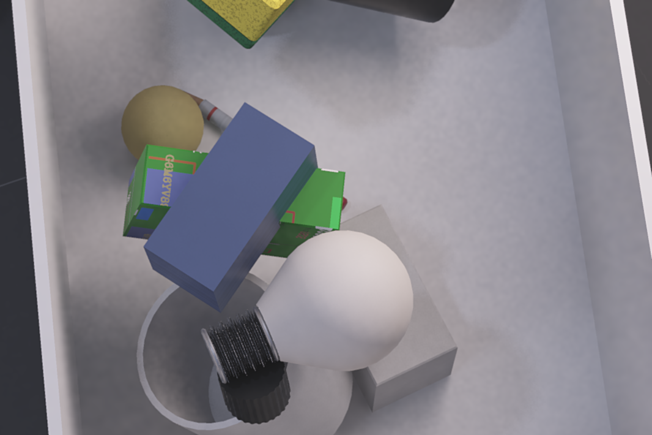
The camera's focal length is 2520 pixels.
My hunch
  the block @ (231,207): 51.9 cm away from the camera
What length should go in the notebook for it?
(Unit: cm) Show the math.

Distance ≈ 107.6 cm
Opposite edges: (178, 285), (286, 128)
Size in pixels = √((286 - 178)² + (285 - 128)²) = 191 px
Real size = distance × size in pixels / focal length = 107.6 × 191 / 2520 = 8.2 cm
